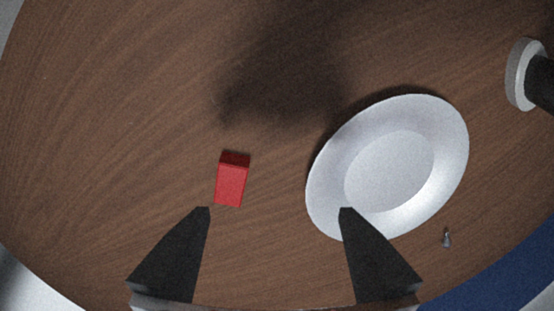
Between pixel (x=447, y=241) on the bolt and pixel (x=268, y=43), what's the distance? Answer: They're about 38.6 centimetres apart.
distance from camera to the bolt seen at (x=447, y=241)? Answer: Maybe 29.1 centimetres.
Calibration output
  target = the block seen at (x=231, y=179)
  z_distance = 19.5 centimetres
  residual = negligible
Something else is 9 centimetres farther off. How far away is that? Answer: That comes to 28.5 centimetres.
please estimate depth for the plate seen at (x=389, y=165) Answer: That's 21.3 centimetres.
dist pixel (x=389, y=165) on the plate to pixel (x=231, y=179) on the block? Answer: Straight line: 15.3 centimetres.
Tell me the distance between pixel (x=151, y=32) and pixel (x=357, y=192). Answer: 24.1 centimetres
